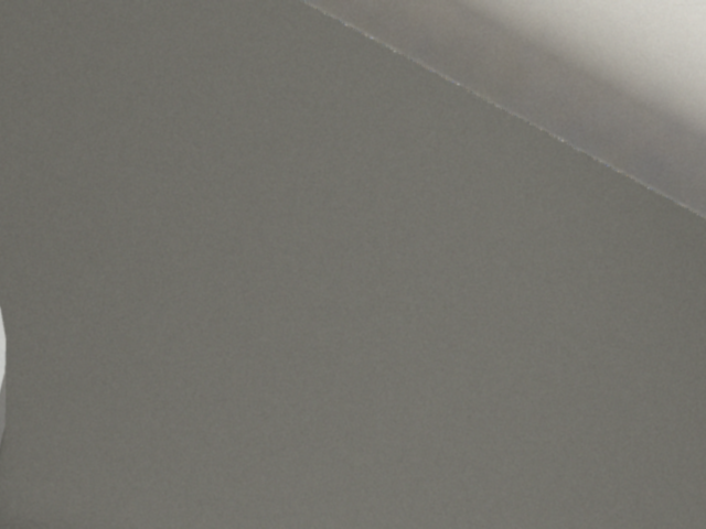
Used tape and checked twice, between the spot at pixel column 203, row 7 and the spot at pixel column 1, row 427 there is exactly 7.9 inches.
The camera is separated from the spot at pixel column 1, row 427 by 30.2 inches.
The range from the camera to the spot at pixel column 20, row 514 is 30 inches.
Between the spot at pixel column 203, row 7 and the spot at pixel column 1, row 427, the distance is 7.9 inches.
